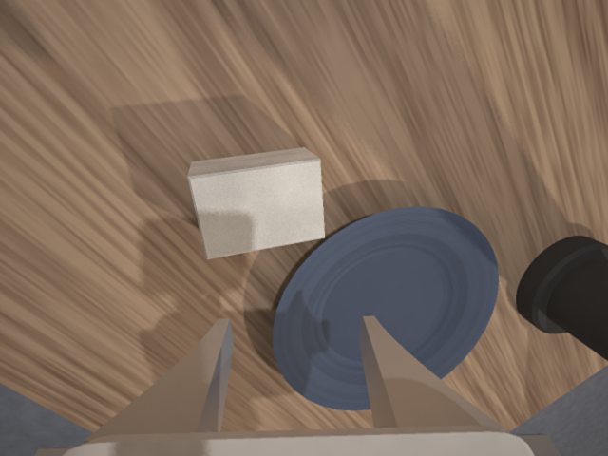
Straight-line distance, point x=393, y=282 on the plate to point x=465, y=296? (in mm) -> In the real scene, point x=393, y=282 on the plate and point x=465, y=296 are separated by 64 millimeters, point to point.
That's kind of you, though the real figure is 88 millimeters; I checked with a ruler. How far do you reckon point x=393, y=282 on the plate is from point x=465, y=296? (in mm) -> Between point x=393, y=282 on the plate and point x=465, y=296, the distance is 88 millimeters.
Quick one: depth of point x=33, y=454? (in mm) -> The camera is separated from point x=33, y=454 by 1852 millimeters.
